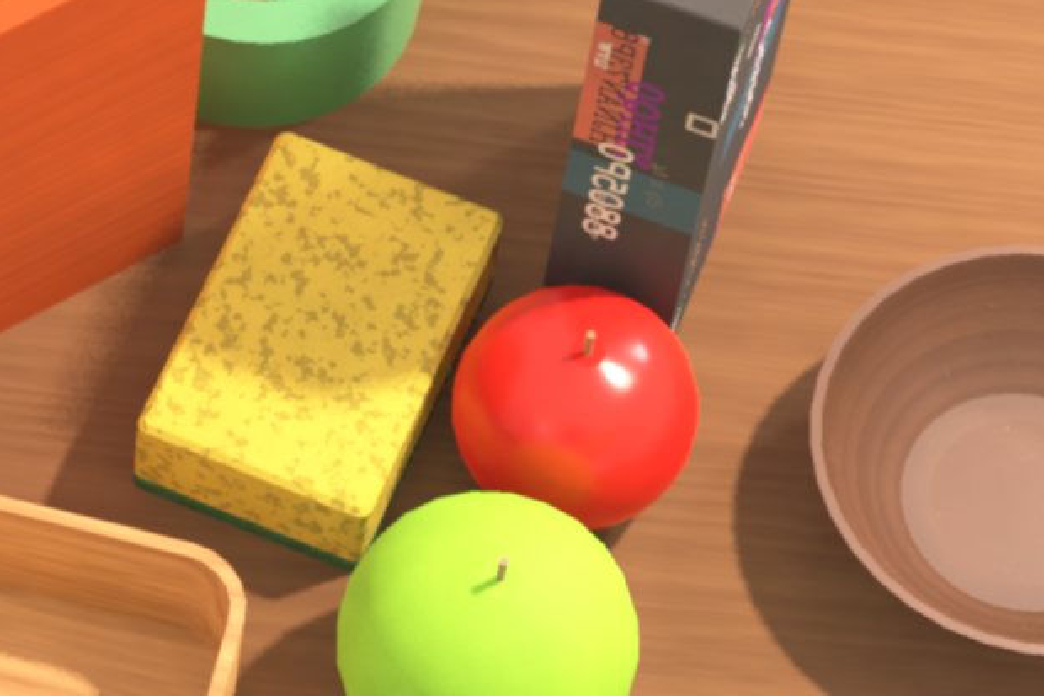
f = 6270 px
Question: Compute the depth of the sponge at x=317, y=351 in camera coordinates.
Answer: It's about 1.81 m away.

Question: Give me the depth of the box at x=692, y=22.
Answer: It's about 1.69 m away.

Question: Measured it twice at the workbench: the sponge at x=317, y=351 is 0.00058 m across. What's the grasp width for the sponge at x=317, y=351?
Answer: That 0.00058 m doesn't fit this picture. I'd estimate 0.08 m.

